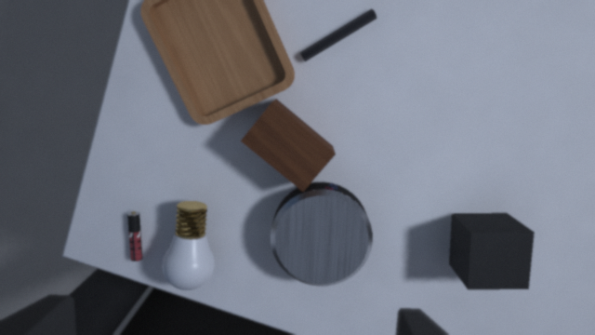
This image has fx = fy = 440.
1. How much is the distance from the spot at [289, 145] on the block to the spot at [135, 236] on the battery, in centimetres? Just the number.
17
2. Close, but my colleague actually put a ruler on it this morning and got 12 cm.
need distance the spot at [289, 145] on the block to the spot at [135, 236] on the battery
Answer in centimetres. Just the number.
12
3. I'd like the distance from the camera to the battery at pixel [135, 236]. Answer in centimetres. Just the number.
28
